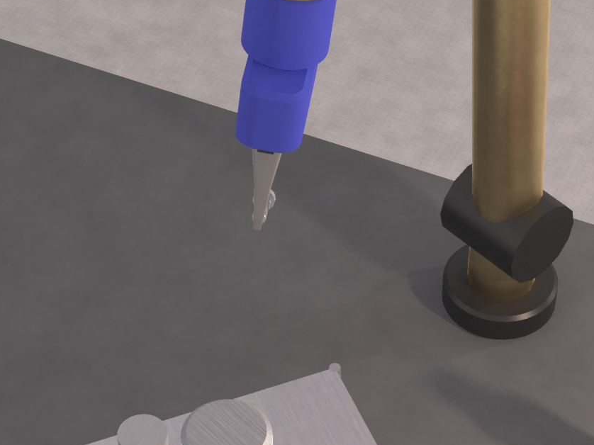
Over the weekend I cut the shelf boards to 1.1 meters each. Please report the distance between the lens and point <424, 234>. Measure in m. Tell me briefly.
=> The distance from the camera to point <424, 234> is 2.18 meters.
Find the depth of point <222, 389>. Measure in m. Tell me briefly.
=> The z-distance from the camera to point <222, 389> is 2.03 meters.
